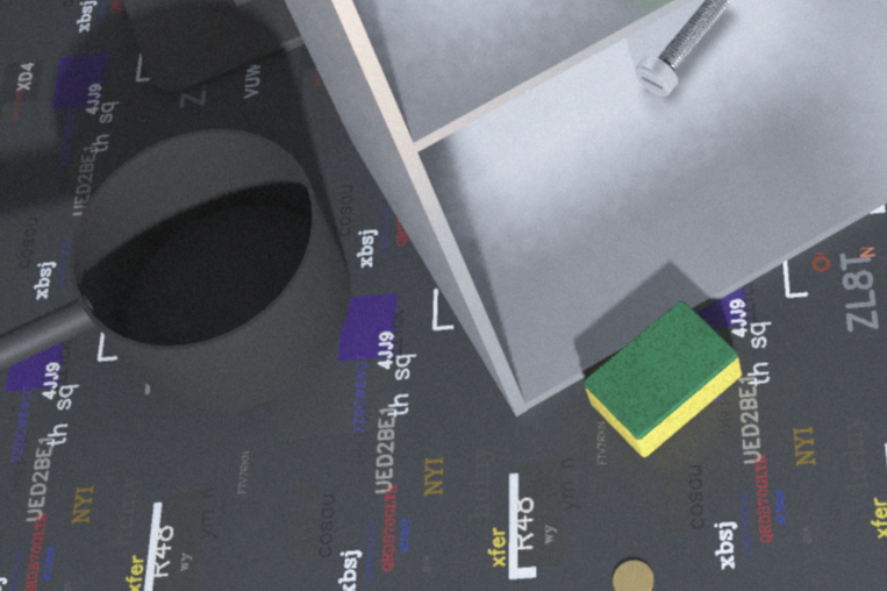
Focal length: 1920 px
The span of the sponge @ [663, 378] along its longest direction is 0.09 m.
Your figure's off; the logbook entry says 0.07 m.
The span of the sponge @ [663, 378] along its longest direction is 0.07 m.
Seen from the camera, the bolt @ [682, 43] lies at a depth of 1.06 m.
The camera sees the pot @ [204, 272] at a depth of 1.06 m.
